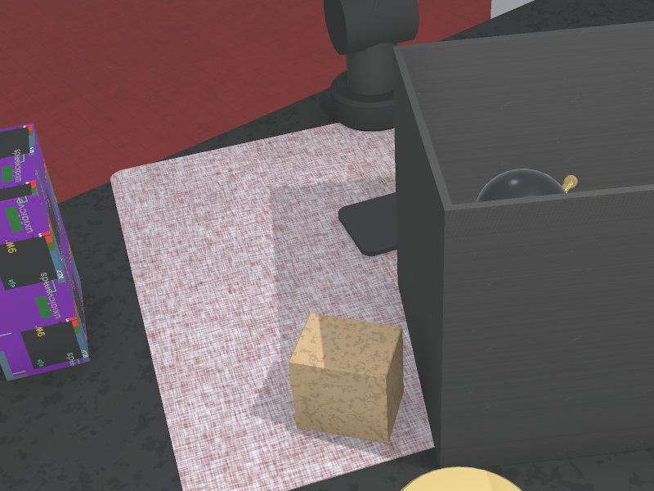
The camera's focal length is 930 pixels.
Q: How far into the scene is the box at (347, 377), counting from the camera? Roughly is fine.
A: Approximately 62 cm.
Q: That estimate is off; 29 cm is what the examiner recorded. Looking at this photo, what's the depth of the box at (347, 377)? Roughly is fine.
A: The camera is 29 cm from the box at (347, 377).
